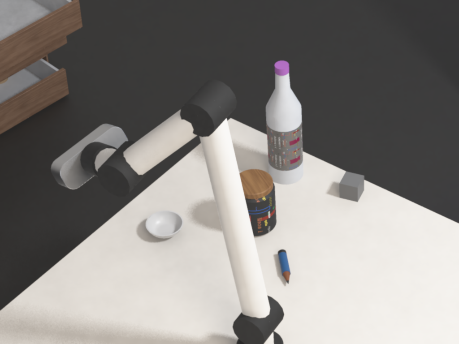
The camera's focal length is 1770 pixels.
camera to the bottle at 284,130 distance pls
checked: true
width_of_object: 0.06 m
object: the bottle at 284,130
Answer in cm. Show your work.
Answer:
Real size ≈ 6.0 cm (from the question)
Edges: (266, 123), (301, 121)
Size in the image = √((301 − 266)² + (123 − 121)²) = 35 px
Distance = focal length × real size ÷ size in the image = 1770 × 6.0 ÷ 35 = 303.4 cm
